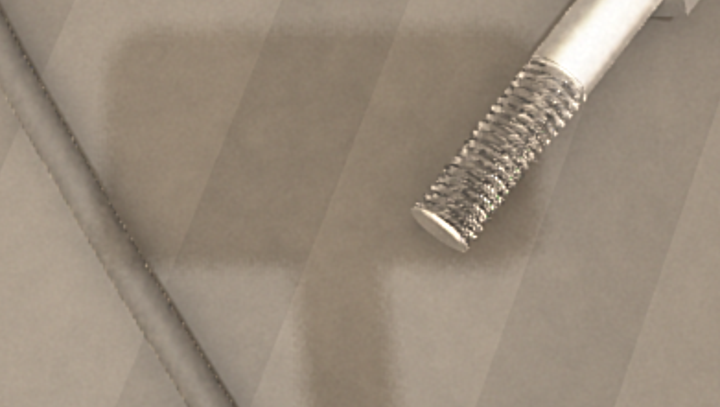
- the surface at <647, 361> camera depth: 18.5 centimeters.
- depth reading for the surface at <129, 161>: 18.6 centimeters.
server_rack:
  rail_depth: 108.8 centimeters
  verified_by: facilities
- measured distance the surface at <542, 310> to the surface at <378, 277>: 2.9 centimeters.
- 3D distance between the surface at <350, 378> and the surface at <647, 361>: 5.1 centimeters.
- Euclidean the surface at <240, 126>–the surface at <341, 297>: 3.6 centimeters.
